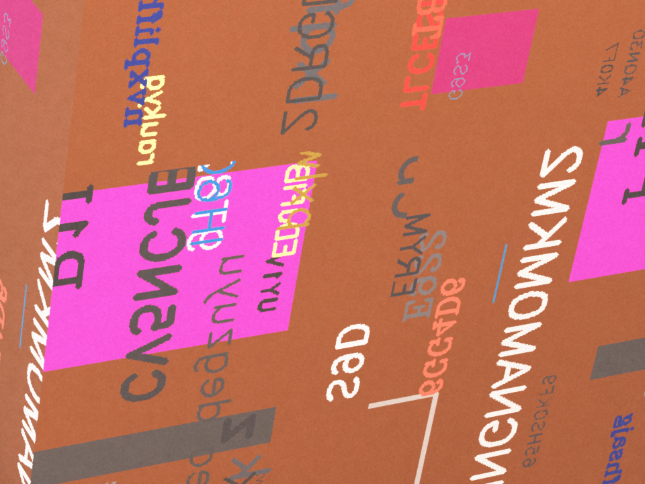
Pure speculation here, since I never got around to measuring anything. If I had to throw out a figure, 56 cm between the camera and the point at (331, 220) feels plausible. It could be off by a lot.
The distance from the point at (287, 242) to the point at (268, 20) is 5 cm.
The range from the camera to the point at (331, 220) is 50 cm.
